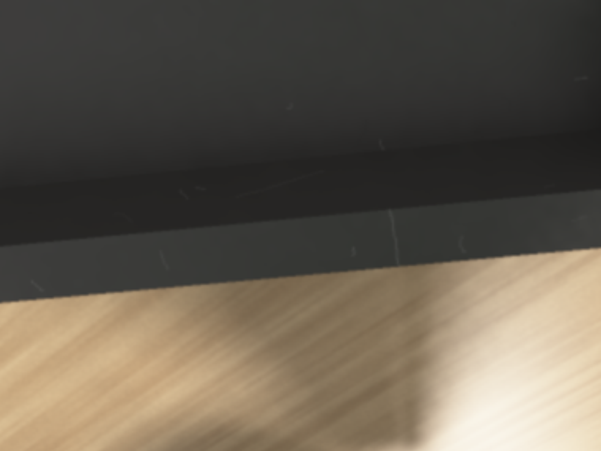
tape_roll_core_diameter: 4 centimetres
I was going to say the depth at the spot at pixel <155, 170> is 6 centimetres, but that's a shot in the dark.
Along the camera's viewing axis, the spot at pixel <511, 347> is 11 centimetres out.
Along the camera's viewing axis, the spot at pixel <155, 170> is 9 centimetres out.
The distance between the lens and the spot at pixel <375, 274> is 10 centimetres.
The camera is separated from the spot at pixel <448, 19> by 8 centimetres.
